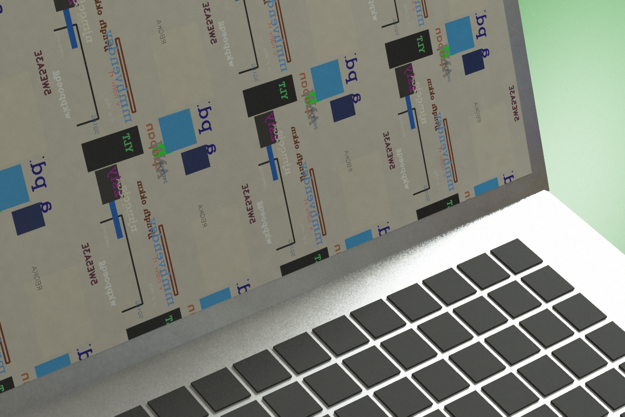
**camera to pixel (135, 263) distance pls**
23.3 in

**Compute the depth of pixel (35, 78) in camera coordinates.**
22.1 in

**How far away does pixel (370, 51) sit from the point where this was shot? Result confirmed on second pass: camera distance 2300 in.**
It looks closer to 25.4 in, so I'd double-check that 2300 in.

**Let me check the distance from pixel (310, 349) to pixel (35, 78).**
5.8 in

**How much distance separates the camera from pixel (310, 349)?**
24.1 in

